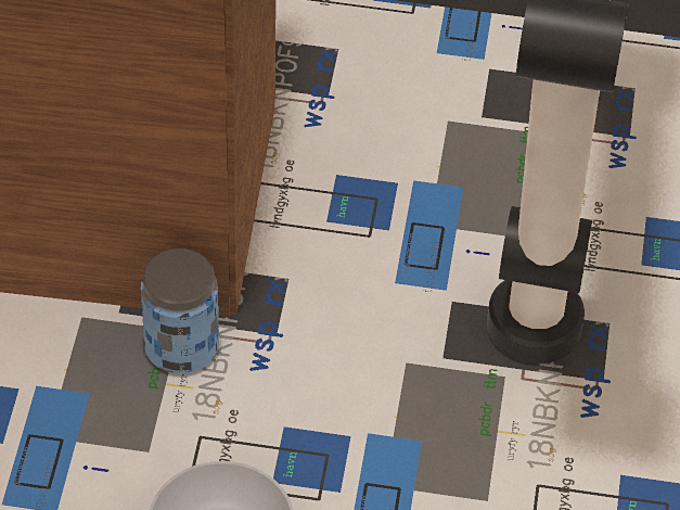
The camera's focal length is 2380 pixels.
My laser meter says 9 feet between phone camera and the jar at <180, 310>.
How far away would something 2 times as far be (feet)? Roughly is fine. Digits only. 18
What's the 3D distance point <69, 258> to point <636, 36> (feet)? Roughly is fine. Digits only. 3
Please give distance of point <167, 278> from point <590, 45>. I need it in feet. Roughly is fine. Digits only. 2
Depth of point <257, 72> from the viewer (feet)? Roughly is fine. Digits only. 9
